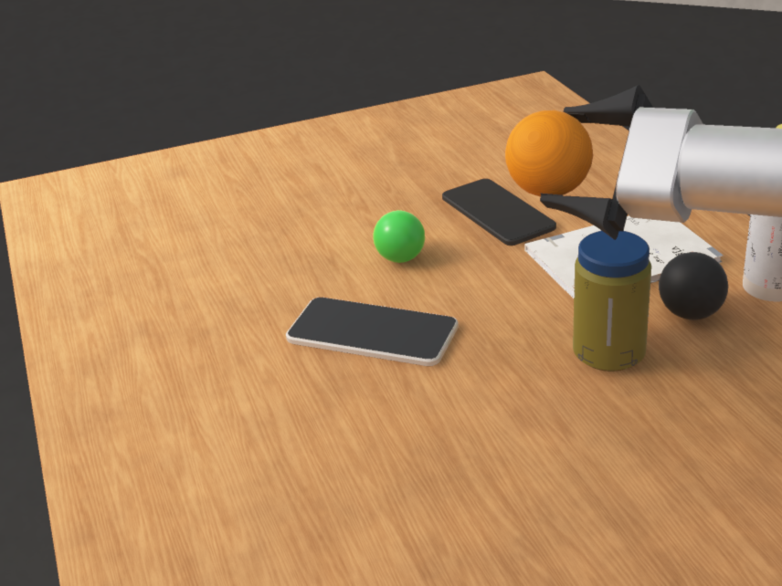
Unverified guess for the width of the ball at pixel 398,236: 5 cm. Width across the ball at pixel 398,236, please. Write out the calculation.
Distance ≈ 116.5 cm
Opposite edges: (373, 236), (424, 236)
Apparent size = 424 − 373 = 51 px
Focal length ≈ 1090 px
True size = distance × apparent size / focal length = 116.5 × 51 / 1090 = 5.5 cm
